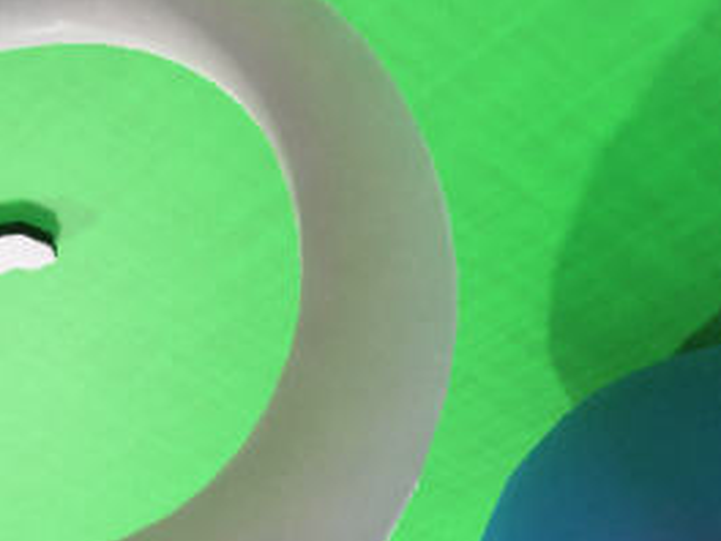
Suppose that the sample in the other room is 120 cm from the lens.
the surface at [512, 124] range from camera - 16.2 cm.
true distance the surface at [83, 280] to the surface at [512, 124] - 5.6 cm.
